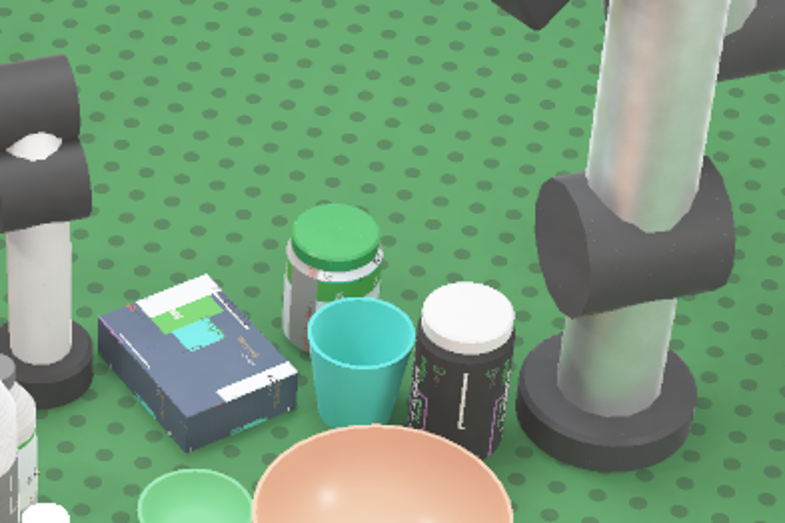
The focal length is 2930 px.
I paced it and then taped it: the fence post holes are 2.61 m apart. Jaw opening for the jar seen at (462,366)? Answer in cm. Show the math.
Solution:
Distance from the camera ≈ 216.5 cm
Endpoints: (414, 362), (509, 375)
Size in pixels = √((509 - 414)² + (375 - 362)²) = 96 px
Real size = distance from the camera × size in pixels / focal length = 216.5 × 96 / 2930 = 7.1 cm
